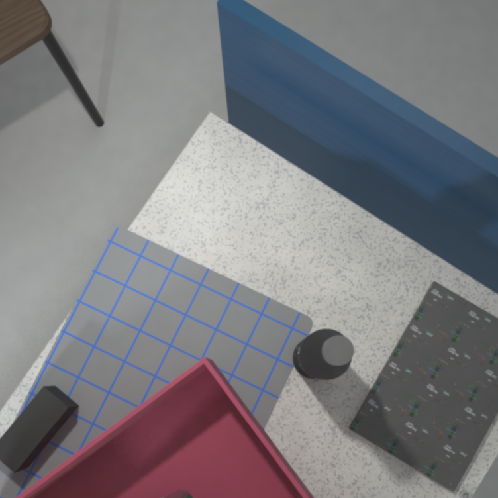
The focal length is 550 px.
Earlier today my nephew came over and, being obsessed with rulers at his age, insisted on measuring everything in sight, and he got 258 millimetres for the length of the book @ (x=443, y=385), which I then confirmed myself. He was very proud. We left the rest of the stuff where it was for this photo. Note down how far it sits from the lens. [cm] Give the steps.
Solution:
Actual span ~ 25.8 cm (your figure)
Edges: (401, 460), (486, 312)
Span in the image = sqrt((486 - 401)**2 + (460 - 312)**2) = 171 px
Distance = focal length * actual span / span in the image = 550 * 25.8 / 171 = 83.0 cm
